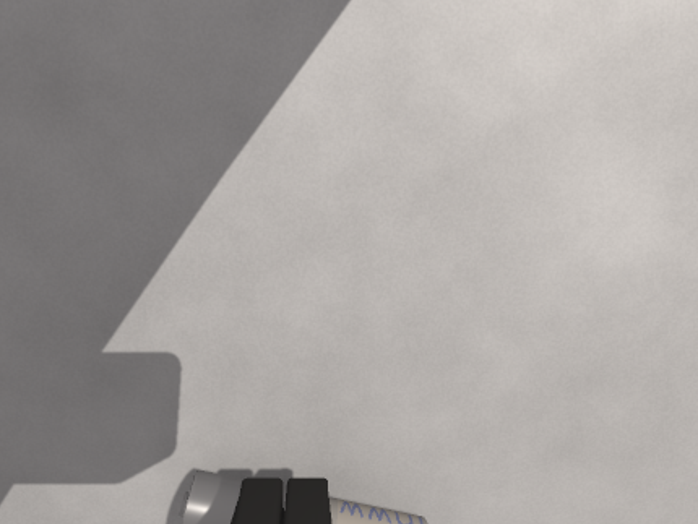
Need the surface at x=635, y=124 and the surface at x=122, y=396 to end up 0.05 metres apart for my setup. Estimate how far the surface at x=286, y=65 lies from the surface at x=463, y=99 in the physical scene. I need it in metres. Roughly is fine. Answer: 0.04 metres
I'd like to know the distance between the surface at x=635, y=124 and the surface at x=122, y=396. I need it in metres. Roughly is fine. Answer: 0.15 metres
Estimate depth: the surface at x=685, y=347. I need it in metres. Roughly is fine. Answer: 0.16 metres
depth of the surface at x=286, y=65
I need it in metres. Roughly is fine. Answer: 0.14 metres
